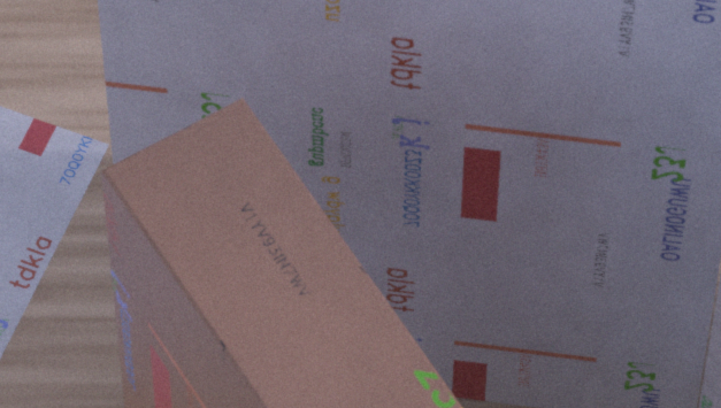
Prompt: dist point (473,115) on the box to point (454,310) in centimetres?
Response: Approximately 9.7 centimeters

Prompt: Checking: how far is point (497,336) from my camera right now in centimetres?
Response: Approximately 106.4 centimeters

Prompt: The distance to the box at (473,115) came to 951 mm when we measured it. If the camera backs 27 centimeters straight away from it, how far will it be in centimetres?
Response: 122.1 centimeters

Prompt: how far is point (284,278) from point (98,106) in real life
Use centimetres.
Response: Approximately 25.8 centimeters

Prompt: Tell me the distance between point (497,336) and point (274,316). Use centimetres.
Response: Approximately 18.3 centimeters

